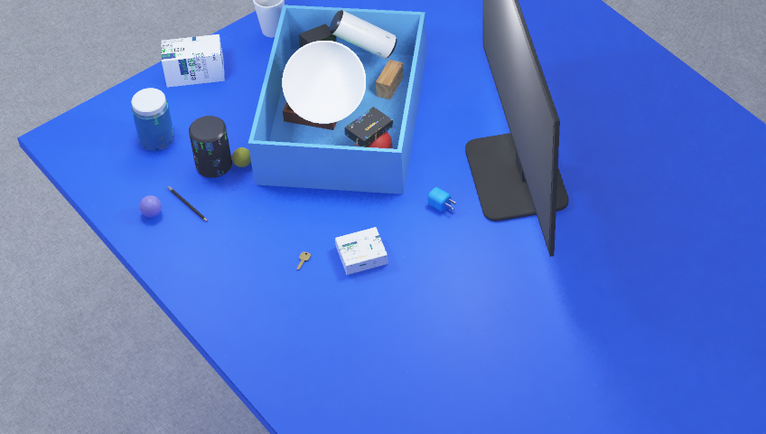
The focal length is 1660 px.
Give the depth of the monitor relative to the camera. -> Around 2.98 m.
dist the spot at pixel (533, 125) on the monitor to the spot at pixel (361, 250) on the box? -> Looks like 0.42 m.
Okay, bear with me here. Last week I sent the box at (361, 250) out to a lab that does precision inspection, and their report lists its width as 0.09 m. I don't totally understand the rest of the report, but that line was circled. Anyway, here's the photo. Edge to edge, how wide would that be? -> 0.09 m
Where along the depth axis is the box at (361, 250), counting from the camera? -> The camera is 3.36 m from the box at (361, 250).
